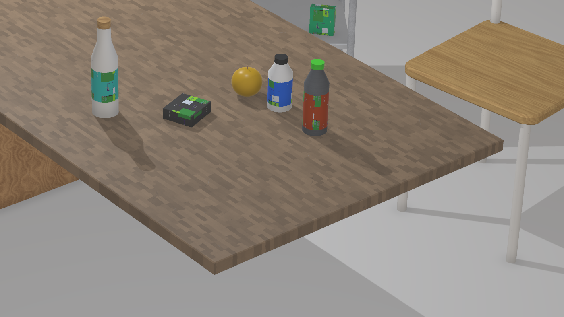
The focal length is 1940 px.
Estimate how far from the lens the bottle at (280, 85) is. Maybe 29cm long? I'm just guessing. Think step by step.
True size ≈ 13.6 cm
Edge pixels: (279, 112), (281, 53)
Size in the image = √((281 - 279)² + (112 - 53)²) = 59 px
Distance from the camera = focal length · true size / size in the image = 1940 · 13.6 / 59 = 447.2 cm
